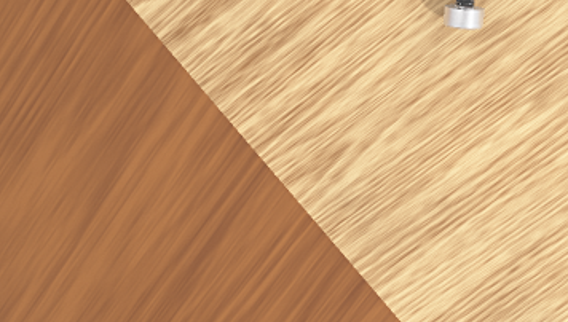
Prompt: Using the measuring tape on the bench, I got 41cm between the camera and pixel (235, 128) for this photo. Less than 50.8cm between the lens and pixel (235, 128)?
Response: yes

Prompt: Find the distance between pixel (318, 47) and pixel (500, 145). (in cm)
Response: It comes to 8.3cm.

